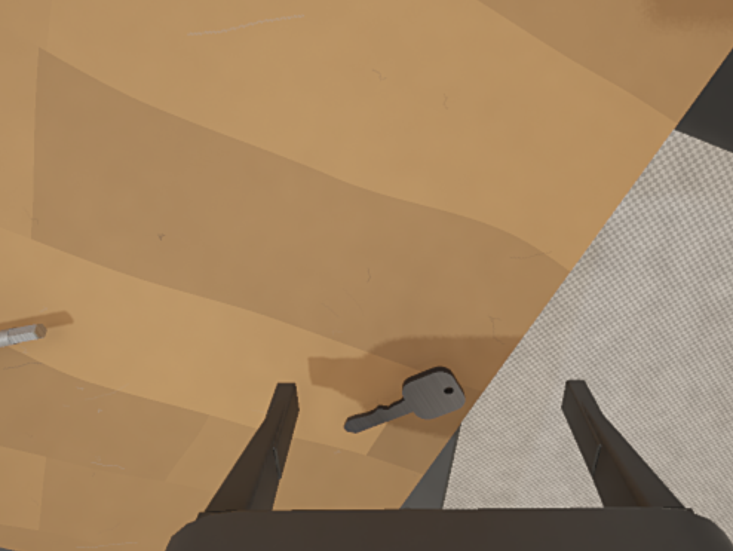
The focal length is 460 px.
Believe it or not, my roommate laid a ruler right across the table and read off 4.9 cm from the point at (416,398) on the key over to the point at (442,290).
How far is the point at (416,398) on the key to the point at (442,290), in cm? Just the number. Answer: 4.9
